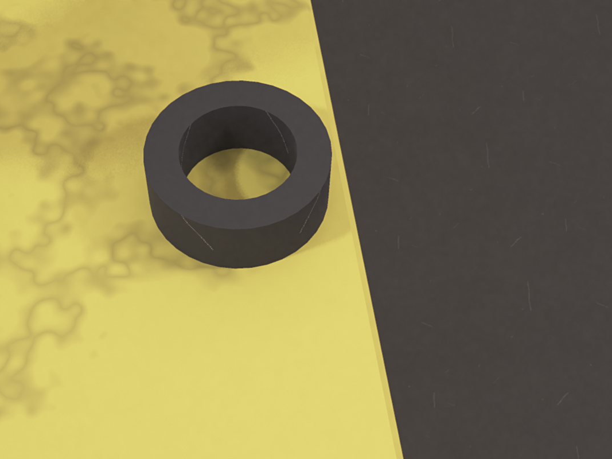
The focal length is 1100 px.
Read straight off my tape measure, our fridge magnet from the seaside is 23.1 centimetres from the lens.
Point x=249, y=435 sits 27 centimetres from the camera.
